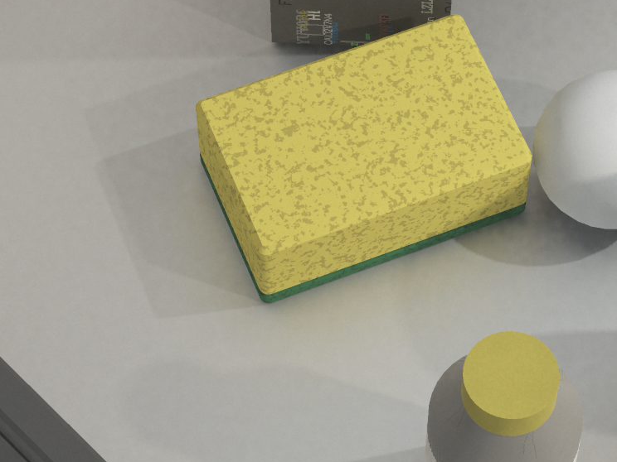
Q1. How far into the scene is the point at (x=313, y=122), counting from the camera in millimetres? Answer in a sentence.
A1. The depth at the point at (x=313, y=122) is 926 millimetres.

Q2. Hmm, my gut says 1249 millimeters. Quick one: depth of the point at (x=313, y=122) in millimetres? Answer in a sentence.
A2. The depth at the point at (x=313, y=122) is 926 millimetres.

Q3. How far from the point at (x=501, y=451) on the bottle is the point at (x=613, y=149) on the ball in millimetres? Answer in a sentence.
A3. As the crow flies, the point at (x=613, y=149) on the ball to the point at (x=501, y=451) on the bottle is 137 millimetres.

